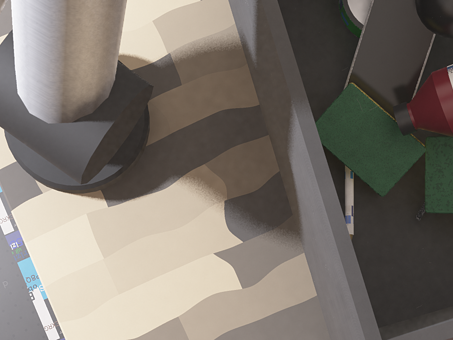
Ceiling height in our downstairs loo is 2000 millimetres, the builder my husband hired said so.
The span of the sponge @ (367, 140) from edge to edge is 64 millimetres.
